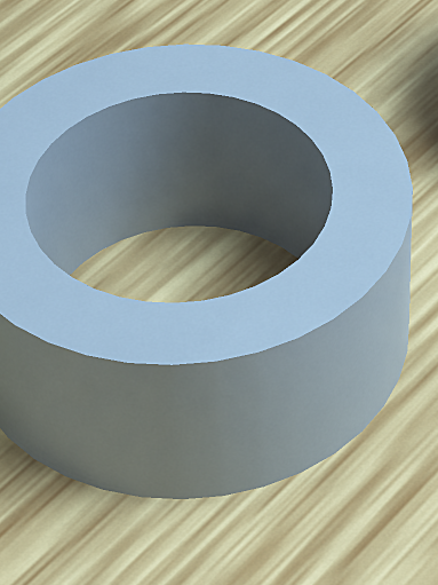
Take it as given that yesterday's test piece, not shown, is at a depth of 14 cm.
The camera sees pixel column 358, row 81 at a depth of 65 cm.
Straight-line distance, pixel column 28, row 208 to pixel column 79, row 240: 4 cm.
